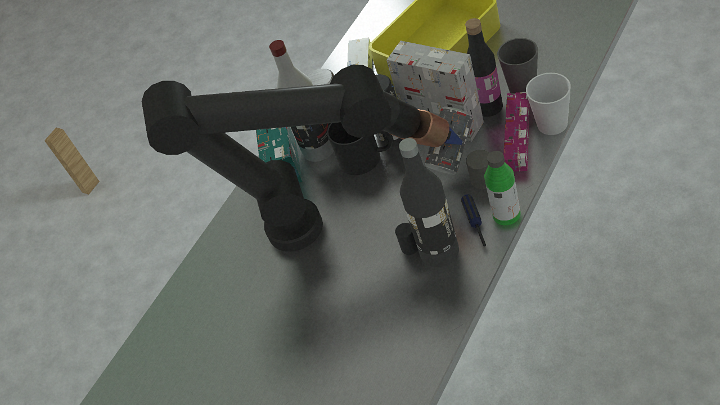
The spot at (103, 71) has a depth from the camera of 3.87 metres.
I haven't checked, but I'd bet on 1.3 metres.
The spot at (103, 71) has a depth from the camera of 3.87 metres.
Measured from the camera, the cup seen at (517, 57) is 1.95 metres away.
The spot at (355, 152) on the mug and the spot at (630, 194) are 1.26 metres apart.
